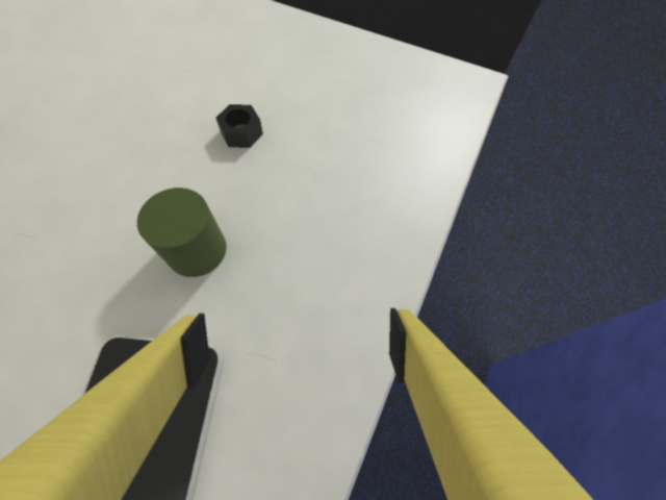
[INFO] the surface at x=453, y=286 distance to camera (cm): 119.5
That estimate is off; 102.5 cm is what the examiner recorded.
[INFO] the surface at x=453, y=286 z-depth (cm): 102.5
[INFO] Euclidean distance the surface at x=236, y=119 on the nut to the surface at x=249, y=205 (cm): 7.3
